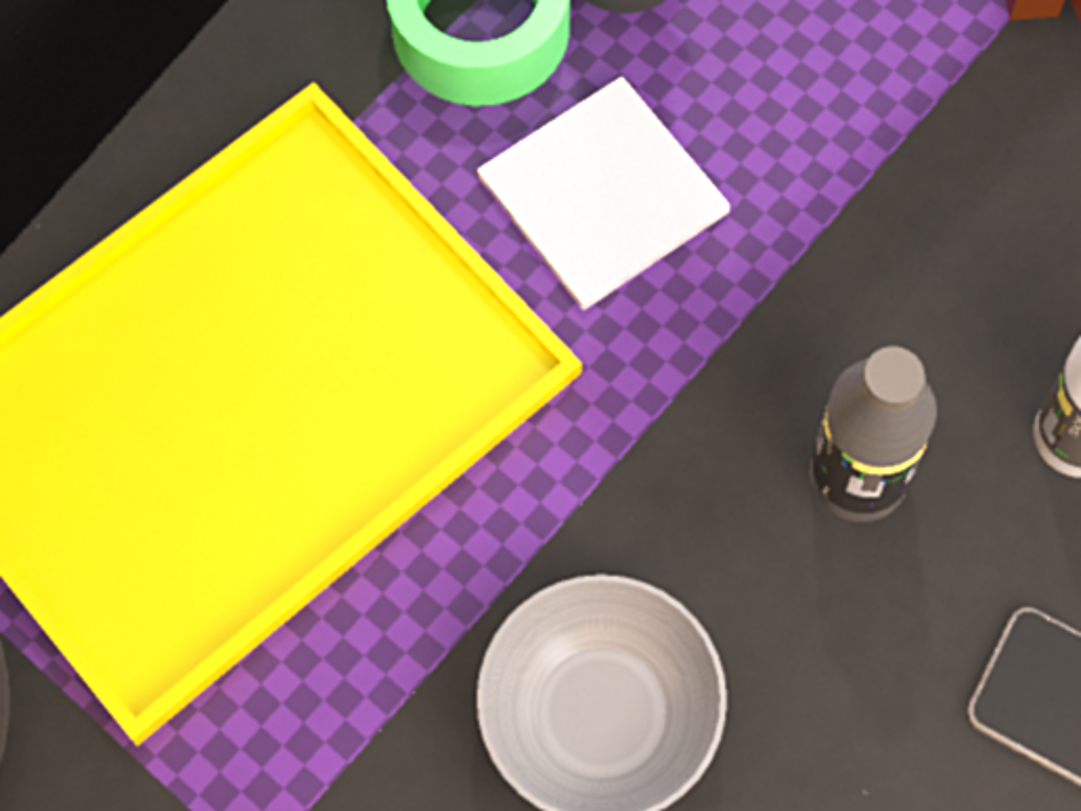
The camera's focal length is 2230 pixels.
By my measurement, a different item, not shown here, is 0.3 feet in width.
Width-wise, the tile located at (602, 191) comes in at 0.4 feet.
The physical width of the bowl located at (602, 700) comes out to 0.4 feet.
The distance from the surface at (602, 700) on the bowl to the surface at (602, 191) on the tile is 1 foot.
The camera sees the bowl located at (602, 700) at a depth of 3.9 feet.
